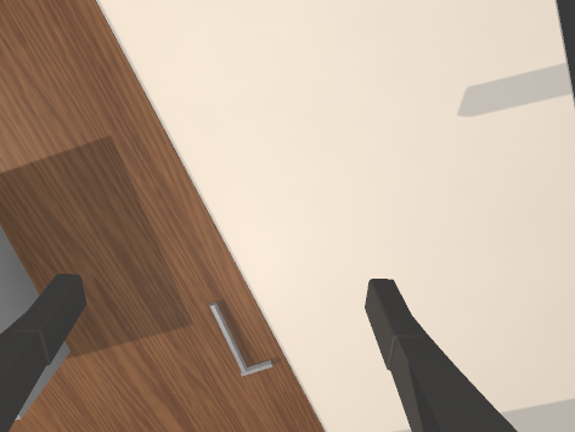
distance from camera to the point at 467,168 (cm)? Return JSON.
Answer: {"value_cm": 24.8}
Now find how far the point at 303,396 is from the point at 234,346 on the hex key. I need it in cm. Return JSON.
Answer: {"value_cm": 6.4}
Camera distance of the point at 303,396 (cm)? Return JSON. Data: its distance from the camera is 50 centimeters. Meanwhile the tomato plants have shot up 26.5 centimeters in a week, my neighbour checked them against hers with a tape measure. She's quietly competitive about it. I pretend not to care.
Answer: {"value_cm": 50}
